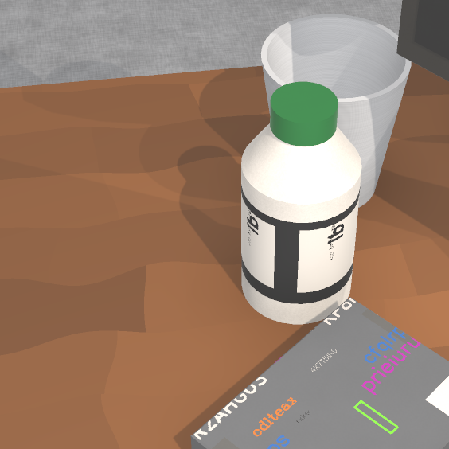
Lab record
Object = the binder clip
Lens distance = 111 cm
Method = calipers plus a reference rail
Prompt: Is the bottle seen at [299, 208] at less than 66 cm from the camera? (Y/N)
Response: Y.

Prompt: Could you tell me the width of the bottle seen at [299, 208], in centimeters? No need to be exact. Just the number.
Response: 5

